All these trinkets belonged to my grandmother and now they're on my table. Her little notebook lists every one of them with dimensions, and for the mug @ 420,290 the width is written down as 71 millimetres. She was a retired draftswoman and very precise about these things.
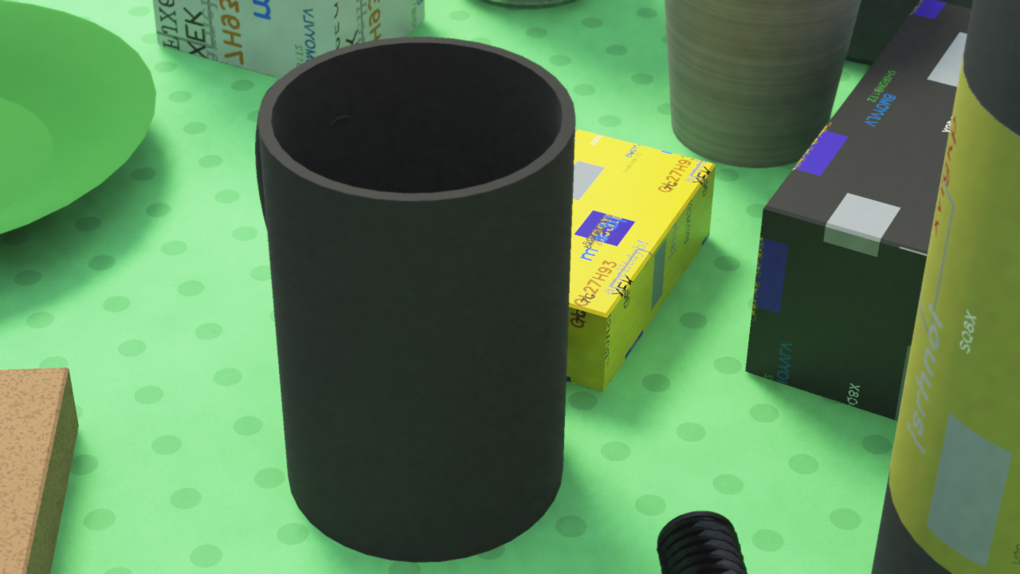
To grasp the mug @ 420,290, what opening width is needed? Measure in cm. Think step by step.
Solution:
True span = 7.1 cm (from the question)
So the width is 7.1 cm.
